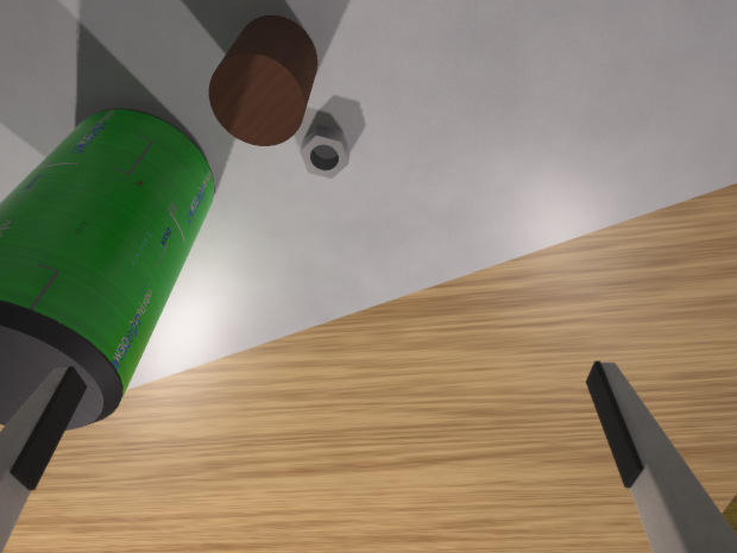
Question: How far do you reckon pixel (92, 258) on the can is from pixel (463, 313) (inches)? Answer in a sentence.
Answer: Taking depth into account, pixel (92, 258) on the can and pixel (463, 313) are 8.2 inches apart.

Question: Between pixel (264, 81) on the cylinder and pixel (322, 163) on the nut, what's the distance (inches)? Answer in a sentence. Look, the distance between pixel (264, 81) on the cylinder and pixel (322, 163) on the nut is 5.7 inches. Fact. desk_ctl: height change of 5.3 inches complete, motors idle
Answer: The vector from pixel (264, 81) on the cylinder to pixel (322, 163) on the nut has a length of 5.7 inches.

